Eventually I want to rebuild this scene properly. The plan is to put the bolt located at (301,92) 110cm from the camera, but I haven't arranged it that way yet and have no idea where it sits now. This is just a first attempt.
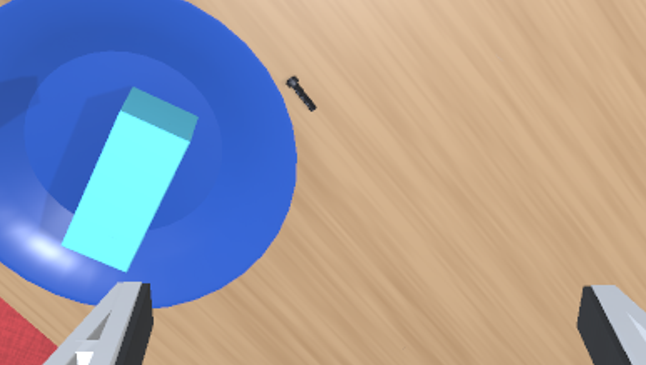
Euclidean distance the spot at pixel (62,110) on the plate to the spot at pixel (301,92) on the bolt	11.8cm.
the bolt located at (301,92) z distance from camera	42.7cm.
